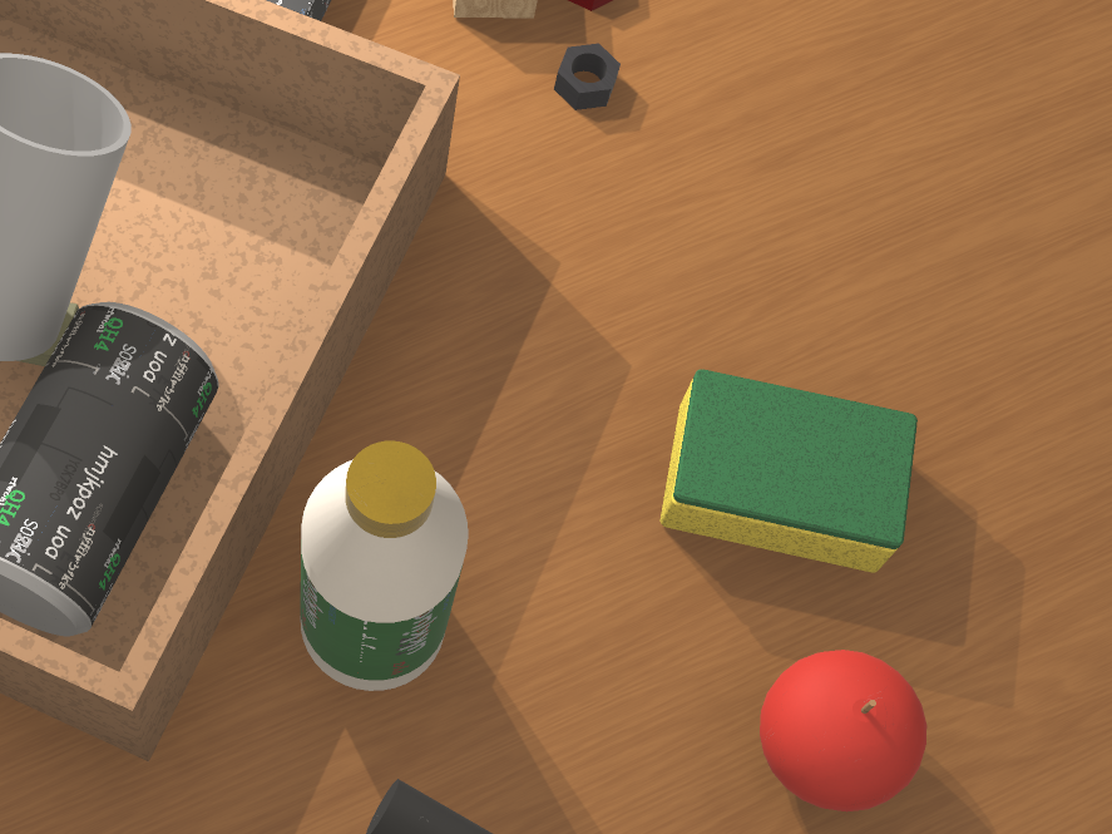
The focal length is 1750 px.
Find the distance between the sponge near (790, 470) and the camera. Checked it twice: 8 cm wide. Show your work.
True span: about 8.0 cm (your figure)
Endpoints: (775, 550), (808, 392)
Span in pixels = sqrt((808 - 775)^2 + (550 - 392)^2) = 161 px
Depth = focal length * true span / span in pixels = 1750 * 8.0 / 161 = 87.0 cm
